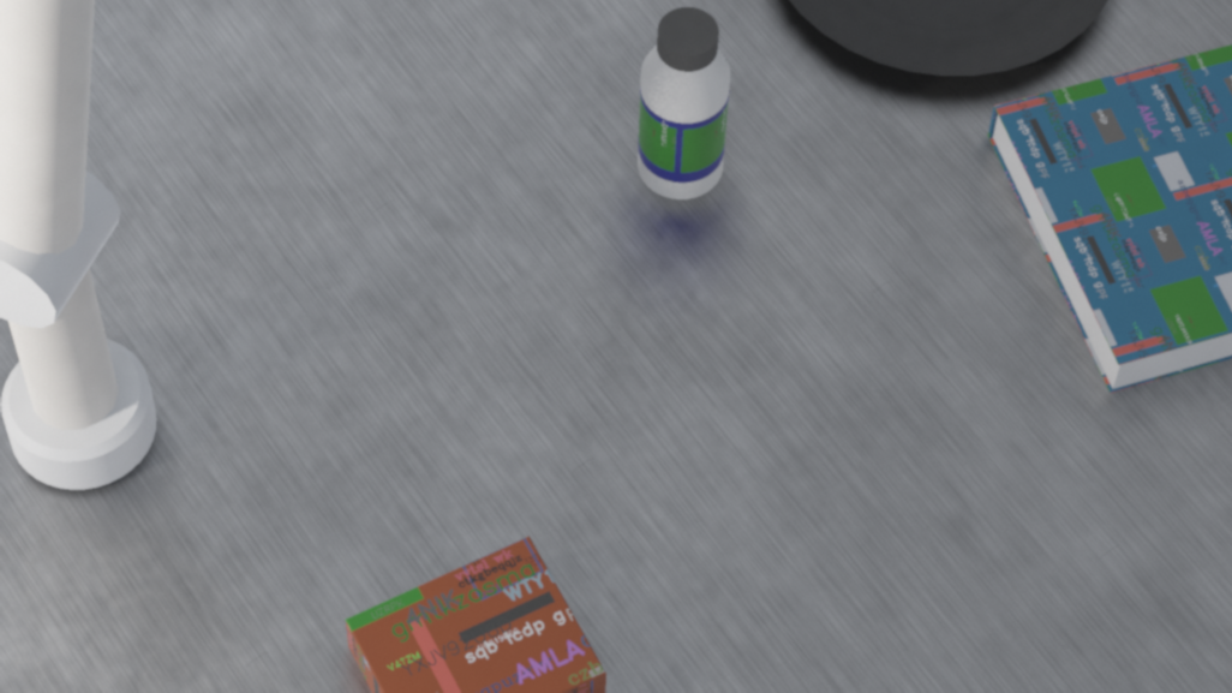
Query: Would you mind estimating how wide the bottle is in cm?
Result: approximately 4 cm
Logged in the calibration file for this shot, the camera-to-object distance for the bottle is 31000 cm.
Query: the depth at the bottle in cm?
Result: About 147 cm, going by the photo. Is 31000 cm a typo?
